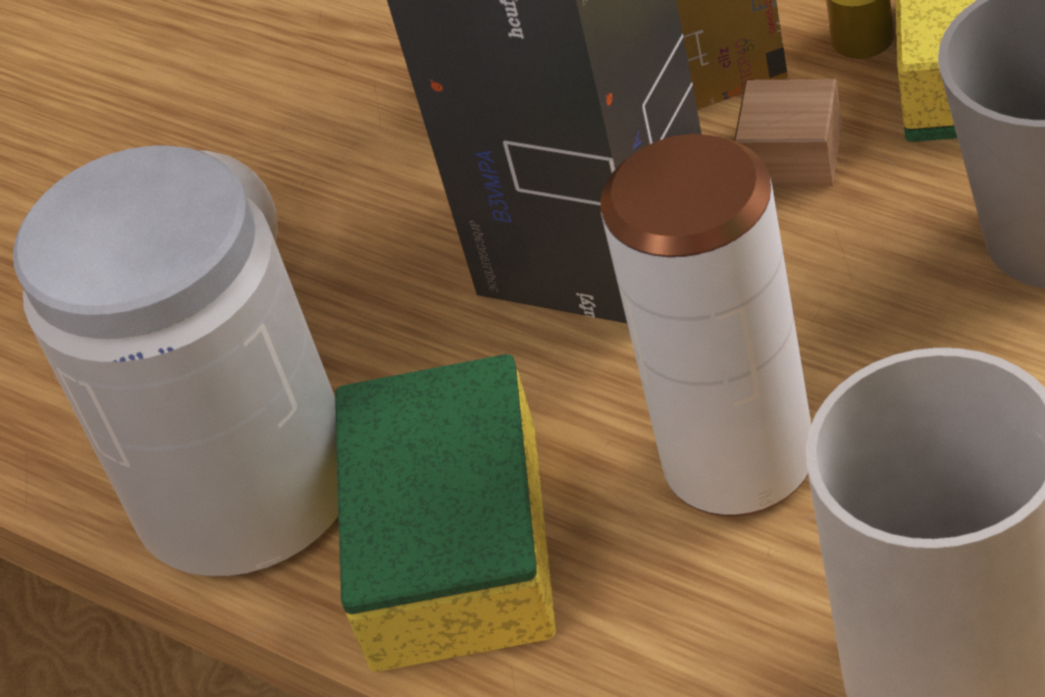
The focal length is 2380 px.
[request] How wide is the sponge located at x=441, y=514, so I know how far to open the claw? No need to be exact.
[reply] My estimate is 7cm.
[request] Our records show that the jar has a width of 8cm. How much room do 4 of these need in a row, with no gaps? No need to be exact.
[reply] That would be 32cm.
